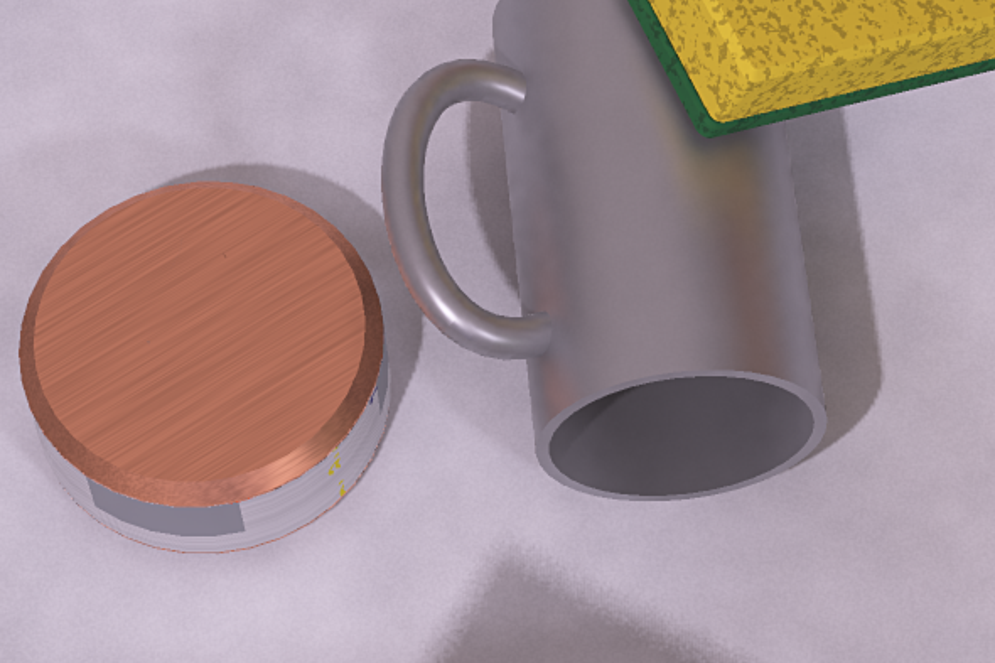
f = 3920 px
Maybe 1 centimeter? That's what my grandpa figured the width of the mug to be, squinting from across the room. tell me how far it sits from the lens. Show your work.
Actual size ≈ 11.9 cm
Opposite edges: (481, 59), (793, 465)
Apparent size = sqrt((793 - 481)^2 + (465 - 59)^2) = 512 px
Distance = focal length * actual size / apparent size = 3920 * 11.9 / 512 = 91.1 cm
